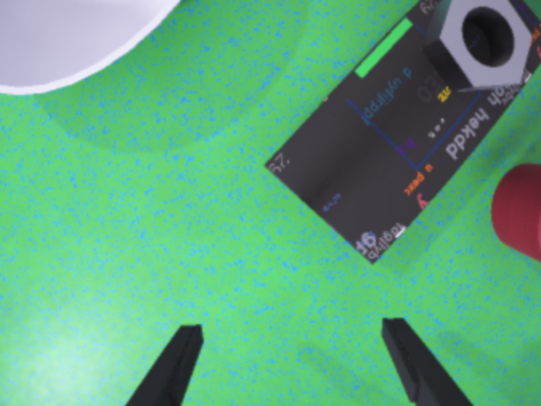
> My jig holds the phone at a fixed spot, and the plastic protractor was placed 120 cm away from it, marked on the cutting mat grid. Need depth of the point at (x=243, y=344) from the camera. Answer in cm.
19.1 cm
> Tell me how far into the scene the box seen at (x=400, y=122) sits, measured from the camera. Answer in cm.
14.8 cm
